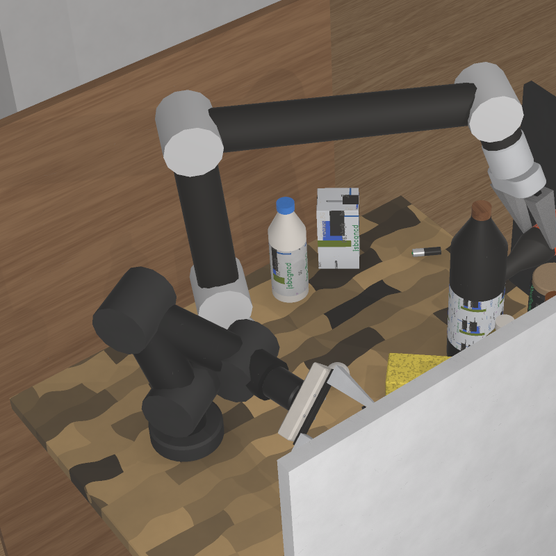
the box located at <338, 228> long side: 0.5 ft
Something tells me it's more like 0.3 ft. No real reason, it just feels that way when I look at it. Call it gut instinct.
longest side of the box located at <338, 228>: 0.5 ft
